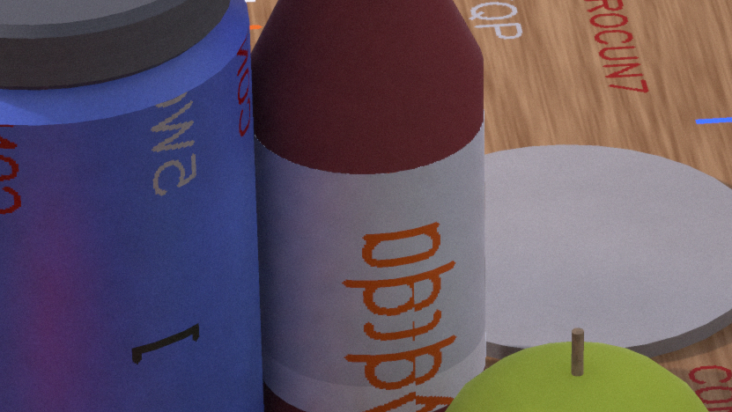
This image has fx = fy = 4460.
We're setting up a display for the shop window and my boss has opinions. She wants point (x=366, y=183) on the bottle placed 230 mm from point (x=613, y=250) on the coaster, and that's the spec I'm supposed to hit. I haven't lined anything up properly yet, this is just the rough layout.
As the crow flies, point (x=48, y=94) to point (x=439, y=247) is 105 mm.
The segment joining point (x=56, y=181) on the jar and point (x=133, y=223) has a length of 20 mm.
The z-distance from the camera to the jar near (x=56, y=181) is 900 mm.
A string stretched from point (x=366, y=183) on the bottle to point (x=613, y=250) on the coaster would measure 127 mm.
